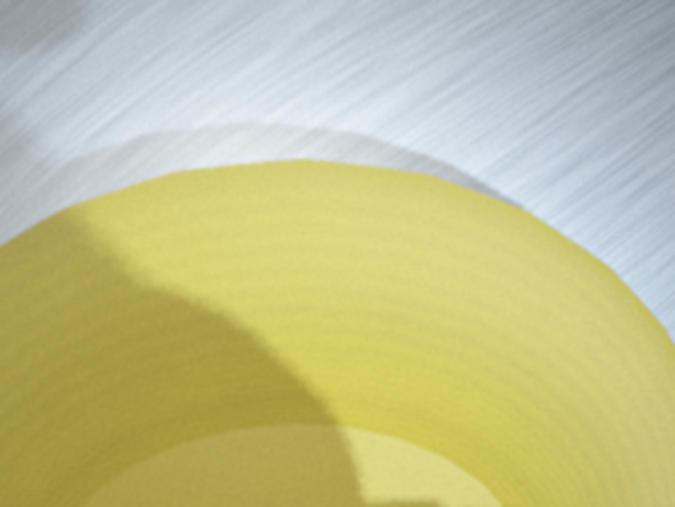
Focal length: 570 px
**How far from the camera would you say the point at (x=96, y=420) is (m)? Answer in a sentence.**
The camera is 0.074 meters from the point at (x=96, y=420).

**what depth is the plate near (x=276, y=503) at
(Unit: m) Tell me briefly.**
0.084 meters.

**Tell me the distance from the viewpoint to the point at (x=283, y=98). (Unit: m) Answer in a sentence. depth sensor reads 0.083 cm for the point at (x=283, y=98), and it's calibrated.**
It looks closer to 0.083 meters, so I'd double-check that 0.083 cm.

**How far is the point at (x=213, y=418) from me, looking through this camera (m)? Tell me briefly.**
Maybe 0.079 meters.

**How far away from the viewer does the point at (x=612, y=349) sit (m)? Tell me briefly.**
Depth: 0.079 meters.

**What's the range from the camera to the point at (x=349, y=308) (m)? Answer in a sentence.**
I'd say 0.075 meters.

